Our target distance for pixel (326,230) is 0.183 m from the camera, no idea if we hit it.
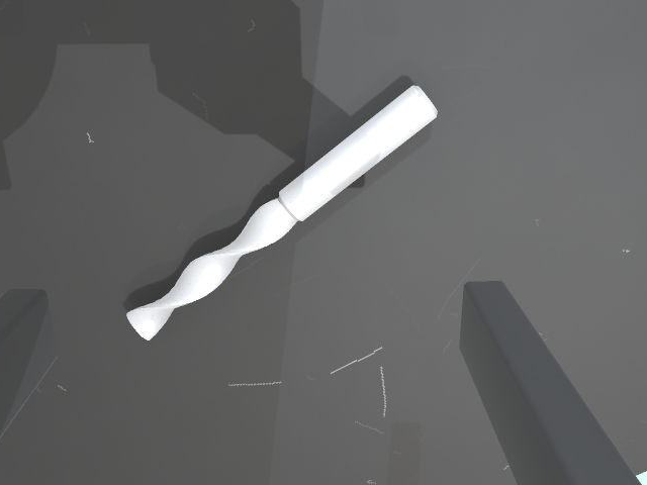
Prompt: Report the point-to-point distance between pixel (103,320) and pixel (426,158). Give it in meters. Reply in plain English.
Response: They're about 0.126 m apart.

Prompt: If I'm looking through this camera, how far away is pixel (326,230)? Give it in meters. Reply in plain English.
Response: Its depth is about 0.217 m.

